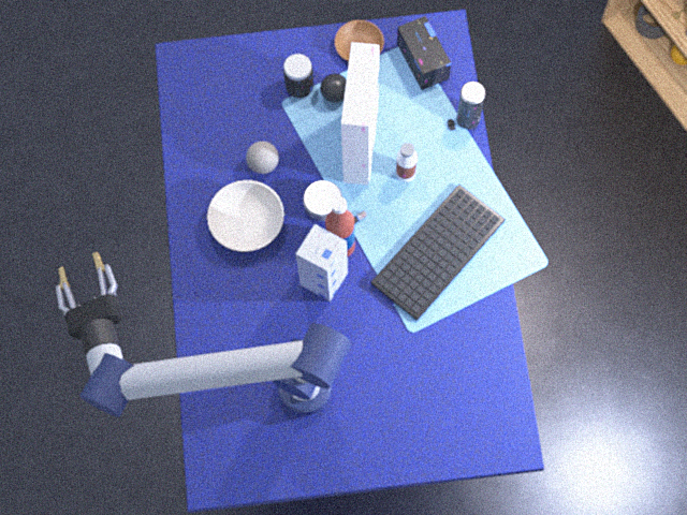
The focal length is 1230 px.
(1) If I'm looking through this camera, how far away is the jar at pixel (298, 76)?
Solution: 2.69m
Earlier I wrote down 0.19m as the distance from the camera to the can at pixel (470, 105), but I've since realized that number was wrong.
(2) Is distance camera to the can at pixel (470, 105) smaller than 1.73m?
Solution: no
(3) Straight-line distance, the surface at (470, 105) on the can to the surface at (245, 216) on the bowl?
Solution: 0.54m
